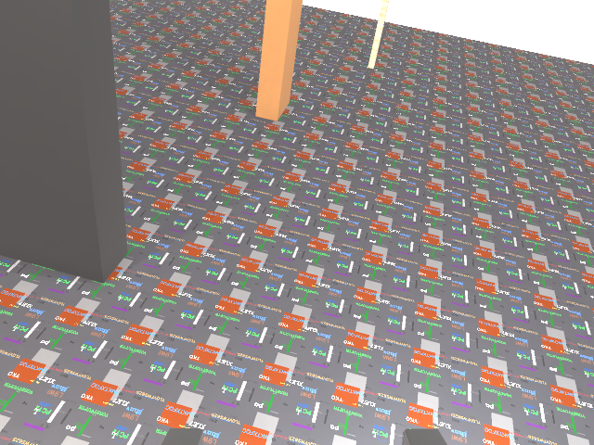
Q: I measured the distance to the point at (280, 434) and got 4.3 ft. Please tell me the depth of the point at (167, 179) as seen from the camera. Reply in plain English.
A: That's 7 ft.
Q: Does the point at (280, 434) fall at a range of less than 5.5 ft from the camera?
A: Yes
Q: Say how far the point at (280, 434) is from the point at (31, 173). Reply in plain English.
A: 3.1 ft
